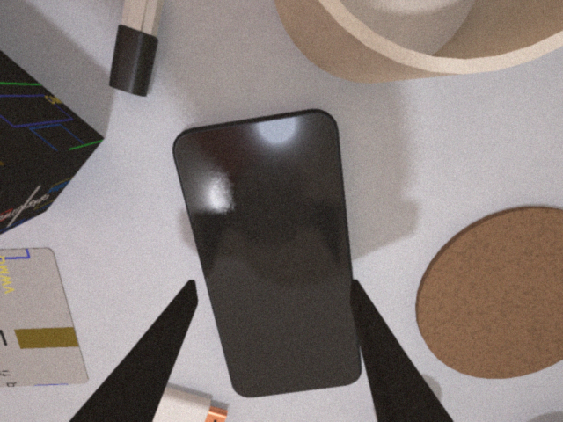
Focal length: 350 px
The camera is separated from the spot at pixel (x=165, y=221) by 17 cm.
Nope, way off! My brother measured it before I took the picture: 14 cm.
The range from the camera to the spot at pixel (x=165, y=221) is 14 cm.
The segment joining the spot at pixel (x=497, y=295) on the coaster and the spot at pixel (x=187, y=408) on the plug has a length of 15 cm.
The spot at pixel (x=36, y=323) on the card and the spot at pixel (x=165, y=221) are 8 cm apart.
